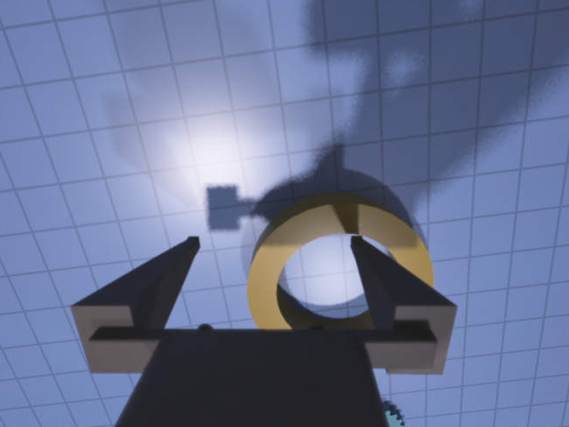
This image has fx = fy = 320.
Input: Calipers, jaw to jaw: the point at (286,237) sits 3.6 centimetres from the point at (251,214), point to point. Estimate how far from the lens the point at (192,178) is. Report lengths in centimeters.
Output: ~21.1 centimetres
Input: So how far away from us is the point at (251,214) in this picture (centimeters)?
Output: ~21.8 centimetres
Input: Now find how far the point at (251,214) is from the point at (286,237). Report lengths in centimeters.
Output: 3.6 centimetres
